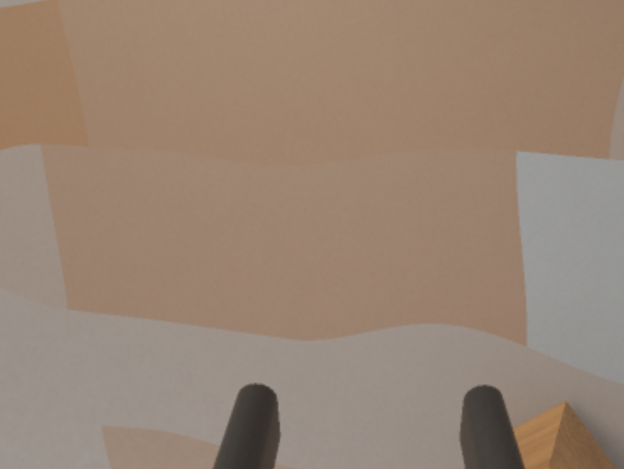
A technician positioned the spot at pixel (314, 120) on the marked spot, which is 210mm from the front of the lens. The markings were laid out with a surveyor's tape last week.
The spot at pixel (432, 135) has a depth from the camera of 189mm.
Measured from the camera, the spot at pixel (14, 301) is 313mm away.
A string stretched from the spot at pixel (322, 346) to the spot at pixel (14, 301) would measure 179mm.
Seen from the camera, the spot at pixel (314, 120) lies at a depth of 210mm.
